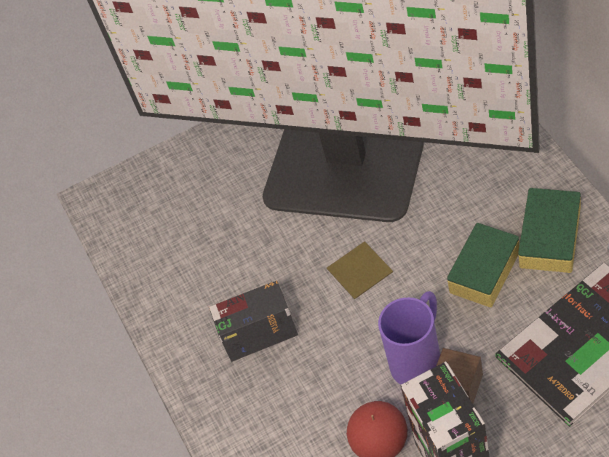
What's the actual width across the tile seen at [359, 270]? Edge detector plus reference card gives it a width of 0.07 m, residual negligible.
No need to estimate: it's 0.07 m.
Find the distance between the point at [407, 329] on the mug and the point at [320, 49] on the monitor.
Straight line: 0.4 m.
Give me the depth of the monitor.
The depth is 1.66 m.
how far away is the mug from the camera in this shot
The depth is 1.67 m.
